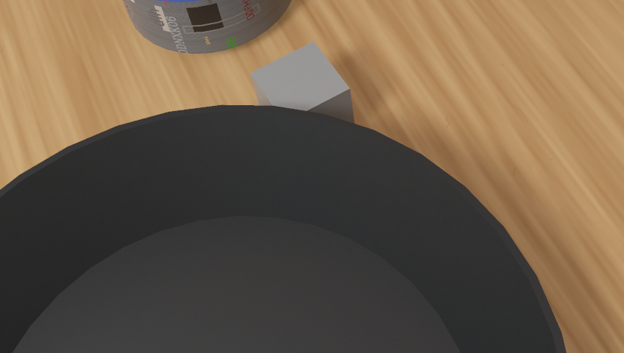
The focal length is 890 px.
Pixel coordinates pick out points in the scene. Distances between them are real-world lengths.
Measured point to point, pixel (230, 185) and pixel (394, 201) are 2.7 inches apart.
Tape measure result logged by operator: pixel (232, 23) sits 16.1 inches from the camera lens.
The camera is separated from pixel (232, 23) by 16.1 inches.
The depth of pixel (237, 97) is 16.3 inches.
